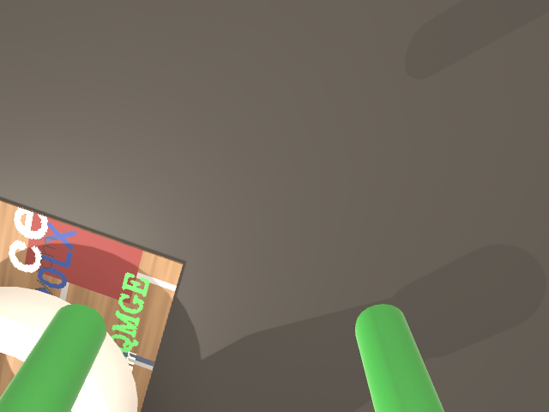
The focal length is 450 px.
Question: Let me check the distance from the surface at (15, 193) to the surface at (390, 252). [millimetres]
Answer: roughly 164mm

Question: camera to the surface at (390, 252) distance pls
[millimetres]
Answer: roughly 185mm

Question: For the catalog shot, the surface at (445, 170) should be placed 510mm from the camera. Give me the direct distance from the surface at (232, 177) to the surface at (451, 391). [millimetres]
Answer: roughly 137mm

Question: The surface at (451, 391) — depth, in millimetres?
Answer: roughly 200mm

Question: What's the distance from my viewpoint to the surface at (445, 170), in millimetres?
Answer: roughly 174mm

